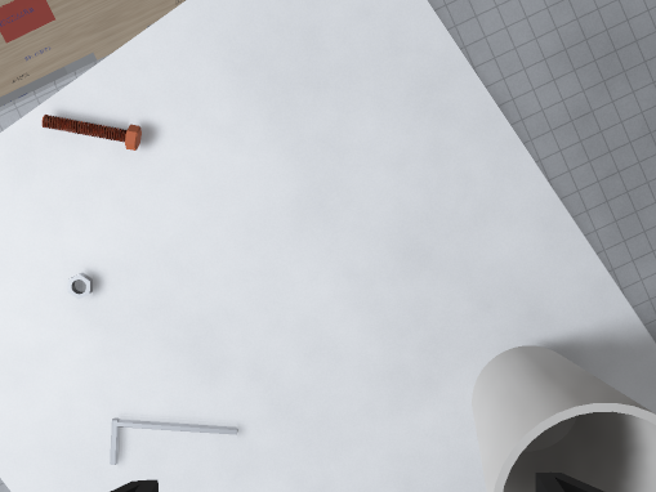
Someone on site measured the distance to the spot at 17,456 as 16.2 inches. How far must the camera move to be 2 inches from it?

It works out to 14.2 inches.

